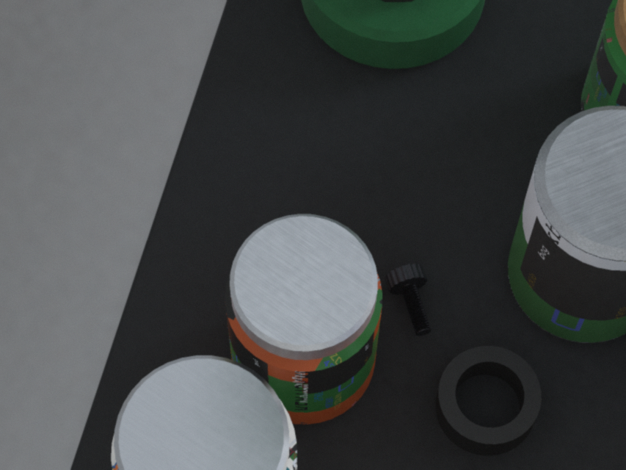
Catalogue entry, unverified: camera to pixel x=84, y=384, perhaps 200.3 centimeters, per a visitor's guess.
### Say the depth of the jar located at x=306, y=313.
~70.3 centimeters

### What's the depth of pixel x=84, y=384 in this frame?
~160.9 centimeters

